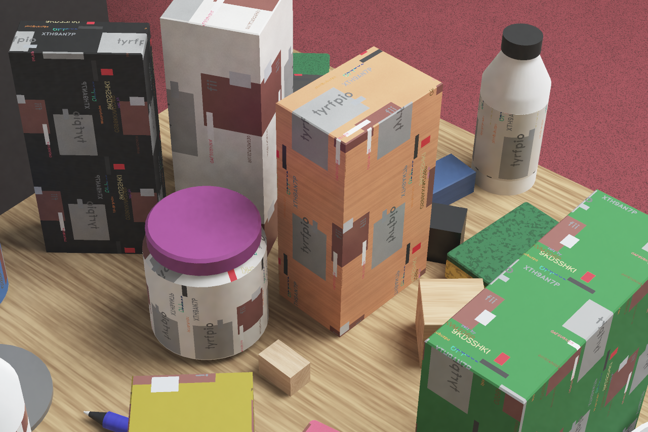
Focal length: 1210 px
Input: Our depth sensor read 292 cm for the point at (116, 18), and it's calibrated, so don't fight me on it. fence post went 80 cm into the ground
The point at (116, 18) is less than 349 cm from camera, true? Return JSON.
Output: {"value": true}
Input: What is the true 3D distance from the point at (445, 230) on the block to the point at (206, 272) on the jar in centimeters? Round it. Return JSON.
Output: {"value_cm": 26}
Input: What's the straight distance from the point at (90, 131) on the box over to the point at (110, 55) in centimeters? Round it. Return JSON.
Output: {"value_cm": 8}
